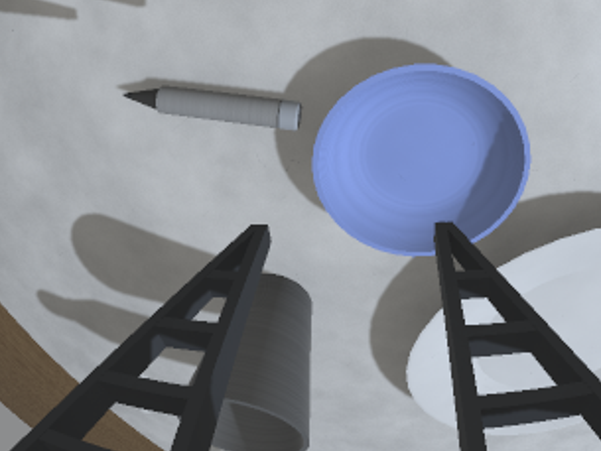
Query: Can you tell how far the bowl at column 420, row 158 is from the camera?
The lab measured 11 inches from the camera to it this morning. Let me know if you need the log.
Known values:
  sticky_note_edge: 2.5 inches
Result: 11 inches
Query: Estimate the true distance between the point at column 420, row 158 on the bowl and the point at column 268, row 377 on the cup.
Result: about 7 inches
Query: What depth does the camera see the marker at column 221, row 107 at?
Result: about 10.6 inches
